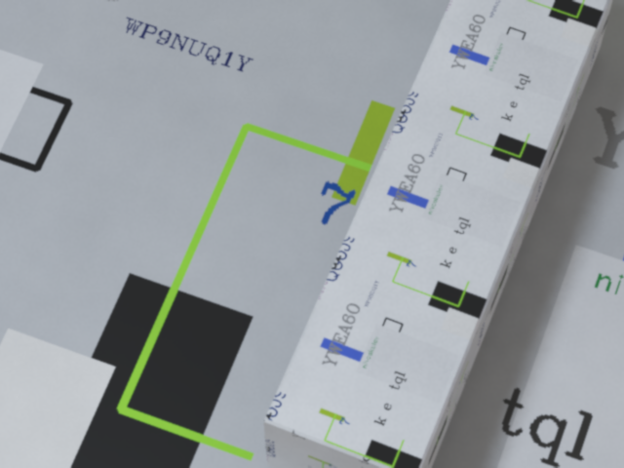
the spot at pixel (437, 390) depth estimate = 53.5 centimeters
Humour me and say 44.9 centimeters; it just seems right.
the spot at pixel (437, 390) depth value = 53.5 centimeters
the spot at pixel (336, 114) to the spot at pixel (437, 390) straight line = 11.8 centimeters
